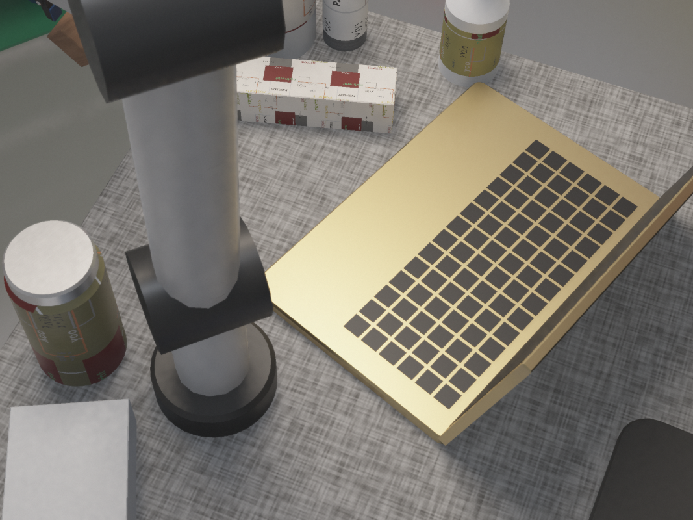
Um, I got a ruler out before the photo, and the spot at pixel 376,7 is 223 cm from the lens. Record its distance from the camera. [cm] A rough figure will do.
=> 223 cm
